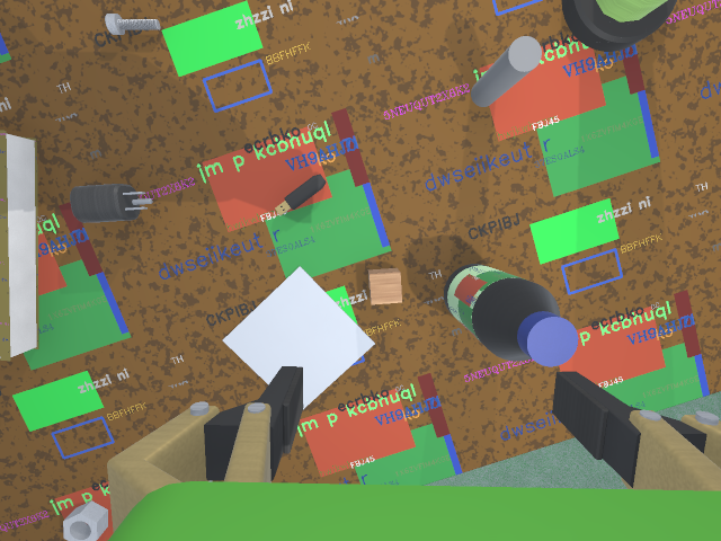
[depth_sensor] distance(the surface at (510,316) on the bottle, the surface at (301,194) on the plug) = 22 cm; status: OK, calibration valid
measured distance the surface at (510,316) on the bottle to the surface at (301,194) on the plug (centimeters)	22
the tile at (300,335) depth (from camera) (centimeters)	40
